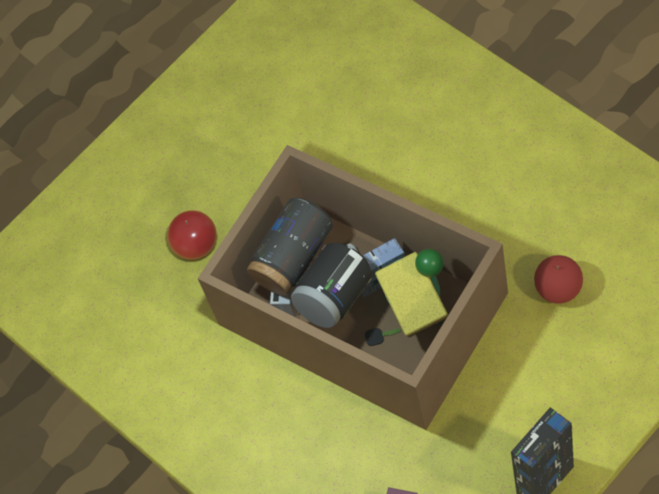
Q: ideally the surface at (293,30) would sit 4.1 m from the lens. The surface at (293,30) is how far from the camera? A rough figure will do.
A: It's 3.1 m away.
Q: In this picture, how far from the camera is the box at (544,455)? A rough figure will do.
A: Close to 2.5 m.
